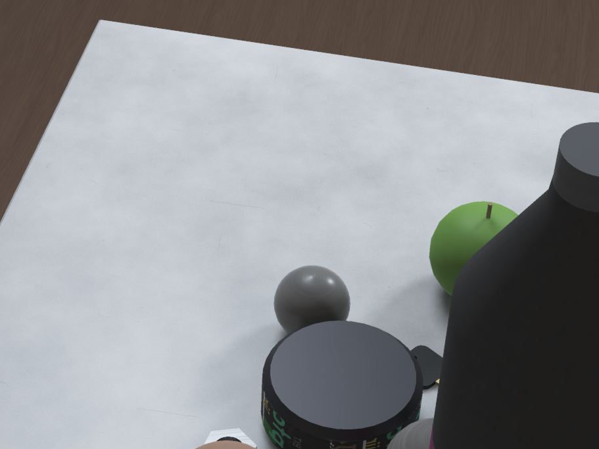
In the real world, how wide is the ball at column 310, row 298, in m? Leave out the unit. 0.041
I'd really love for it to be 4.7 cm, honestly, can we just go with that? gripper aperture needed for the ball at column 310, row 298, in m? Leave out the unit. 0.041
